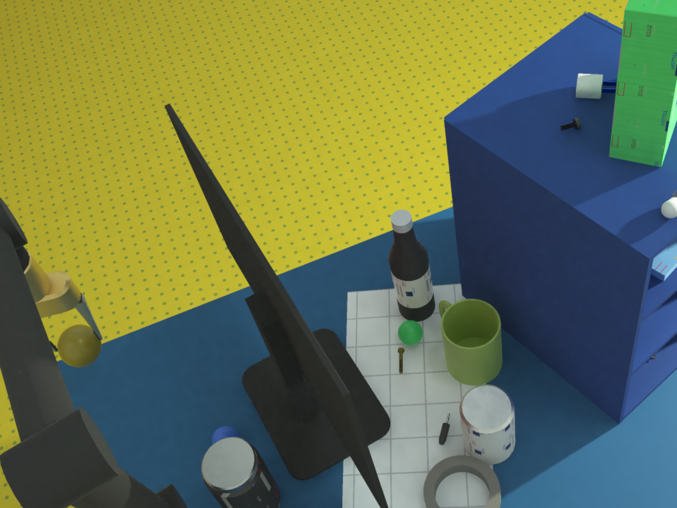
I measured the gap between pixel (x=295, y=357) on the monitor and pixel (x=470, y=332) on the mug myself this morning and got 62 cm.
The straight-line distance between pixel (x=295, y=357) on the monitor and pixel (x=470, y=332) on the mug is 62 cm.
